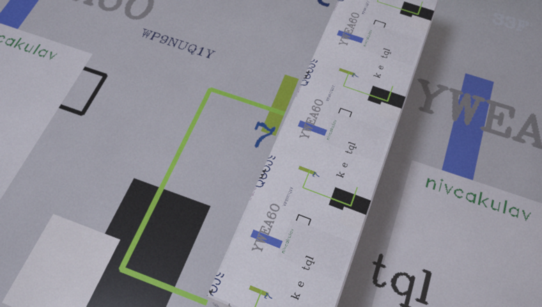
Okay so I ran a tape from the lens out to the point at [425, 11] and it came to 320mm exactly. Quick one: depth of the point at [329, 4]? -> 395mm
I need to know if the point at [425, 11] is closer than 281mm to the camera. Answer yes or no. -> no
